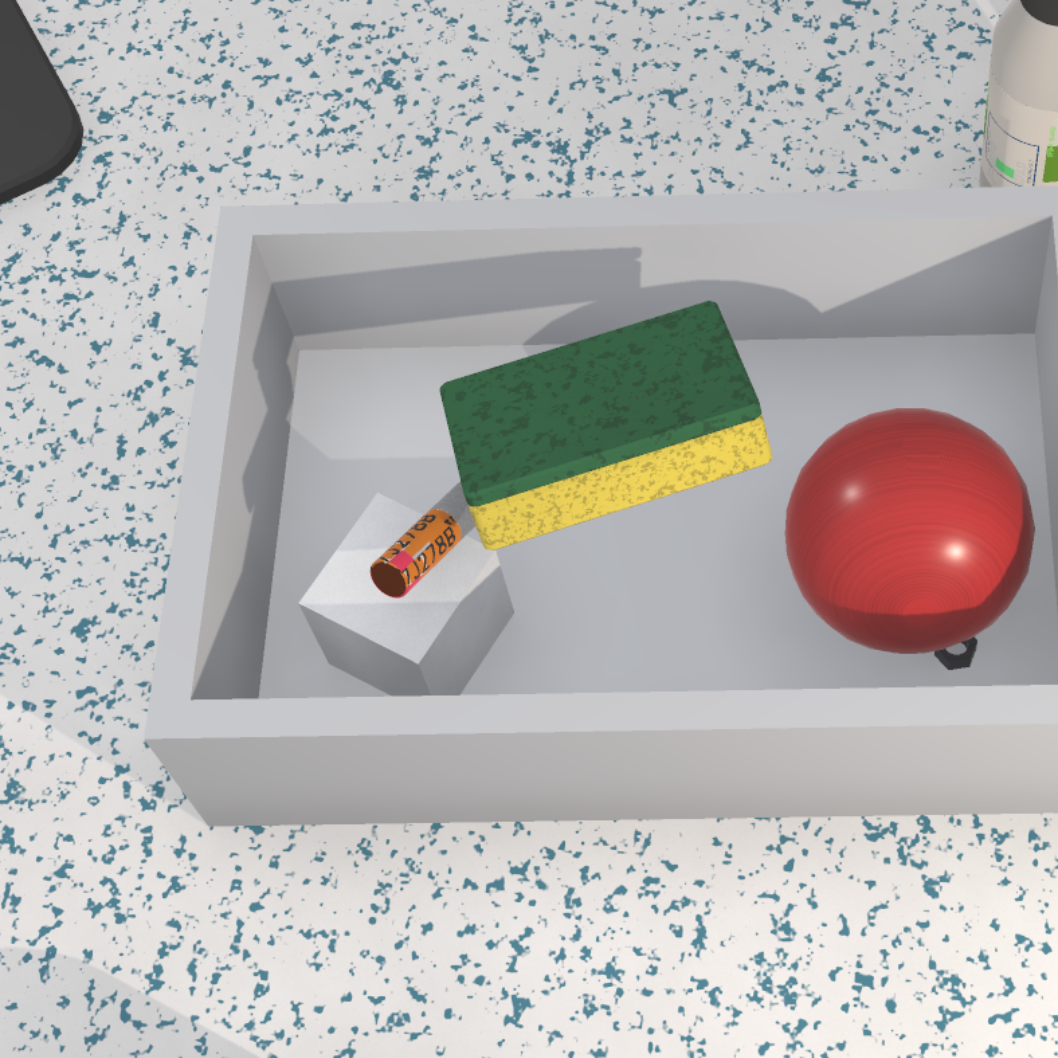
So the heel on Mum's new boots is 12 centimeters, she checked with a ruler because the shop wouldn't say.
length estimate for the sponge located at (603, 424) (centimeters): 9.6
